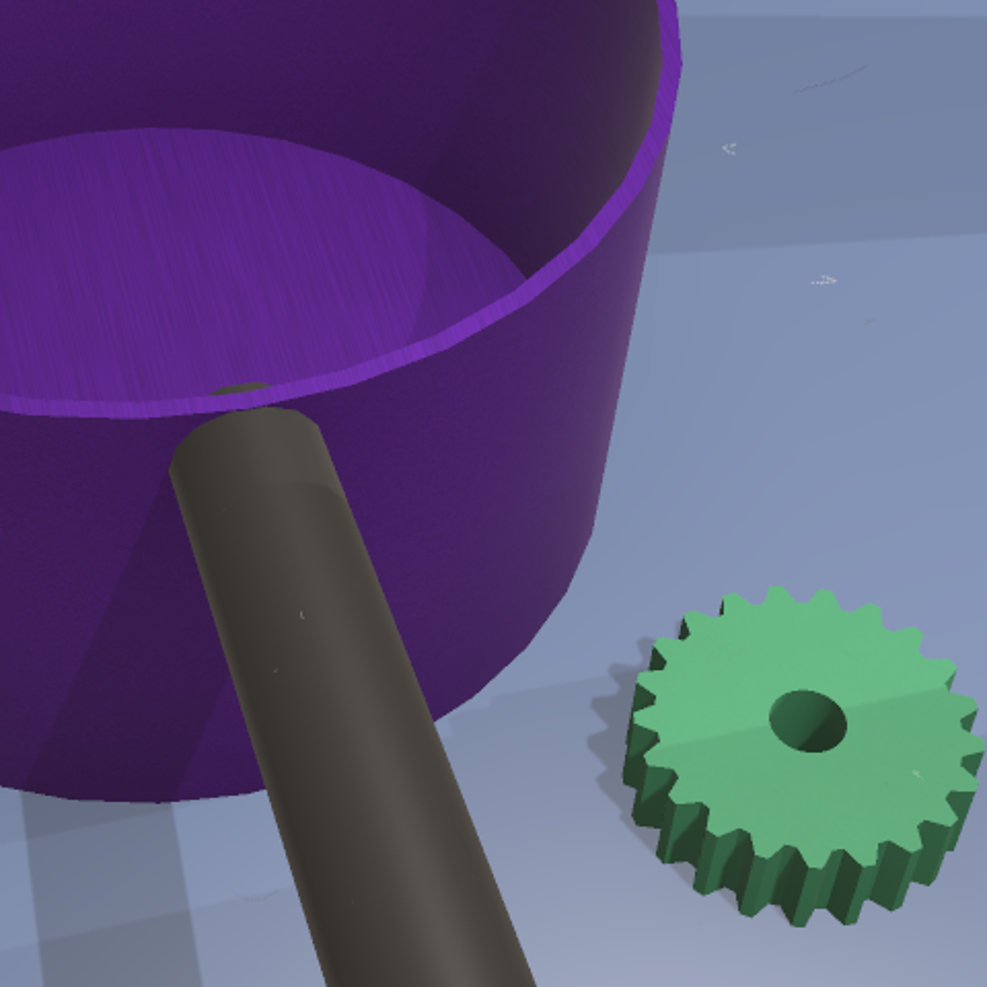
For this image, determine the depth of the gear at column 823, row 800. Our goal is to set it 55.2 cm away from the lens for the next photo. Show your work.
Actual span ≈ 5.4 cm
Opposite edges: (630, 717), (973, 795)
Apparent span = sqrt((973 - 630)^2 + (795 - 717)^2) = 352 px
Focal length ≈ 2570 px
Distance from the camera = focal length * actual span / apparent span = 2570 * 5.4 / 352 = 39.4 cm
